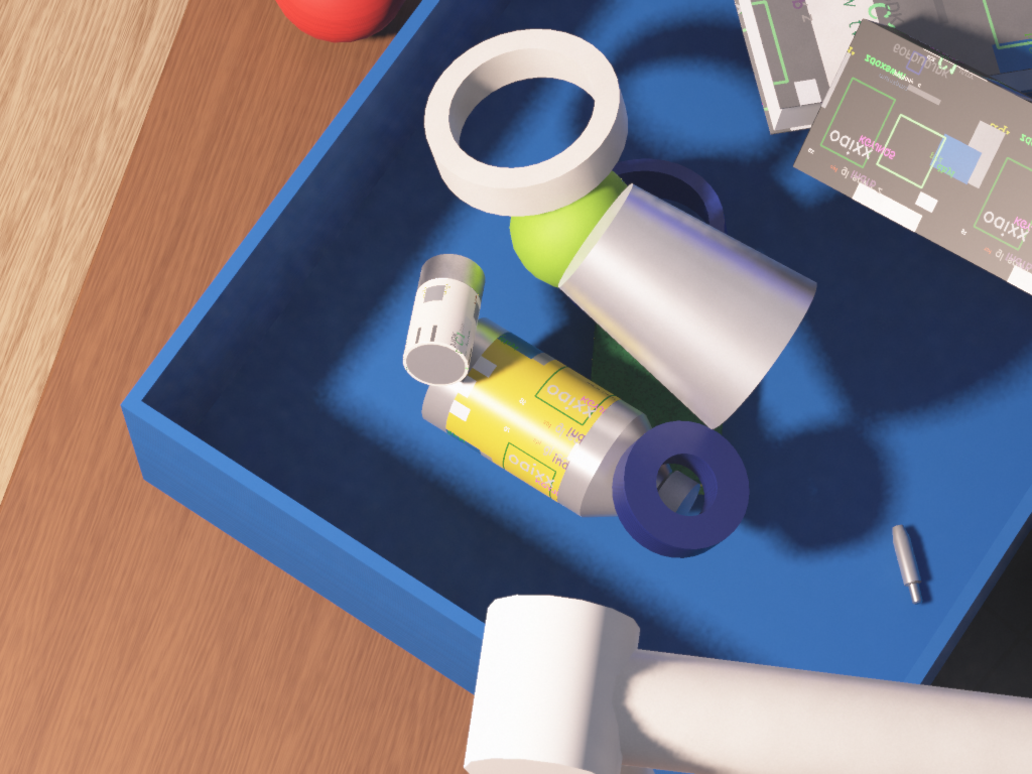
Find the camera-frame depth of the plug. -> Looks like 1.8 m.
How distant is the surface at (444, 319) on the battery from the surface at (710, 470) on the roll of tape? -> I'd say 0.15 m.
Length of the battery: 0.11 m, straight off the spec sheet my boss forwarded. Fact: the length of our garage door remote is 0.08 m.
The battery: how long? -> It's 0.11 m long.
